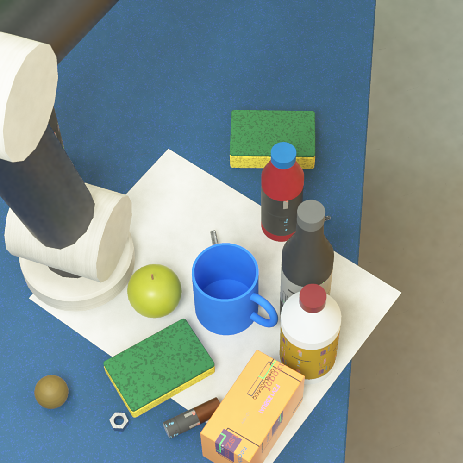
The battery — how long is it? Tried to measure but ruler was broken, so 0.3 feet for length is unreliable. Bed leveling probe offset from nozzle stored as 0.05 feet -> Somewhere around 0.2 feet.
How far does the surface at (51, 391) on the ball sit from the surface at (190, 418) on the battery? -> Roughly 0.5 feet in a straight line.
